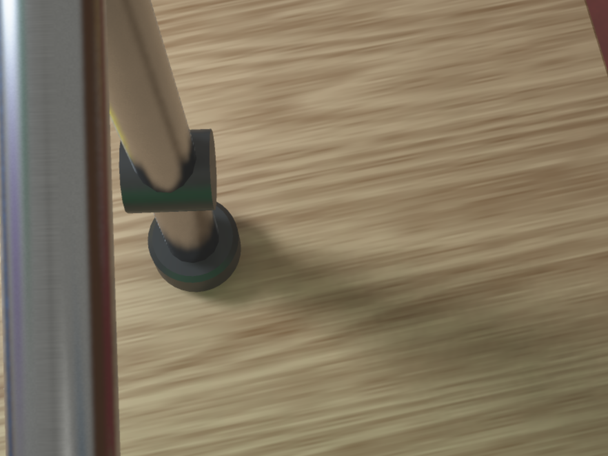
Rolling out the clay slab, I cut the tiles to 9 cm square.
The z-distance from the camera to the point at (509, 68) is 103 cm.
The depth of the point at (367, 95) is 102 cm.
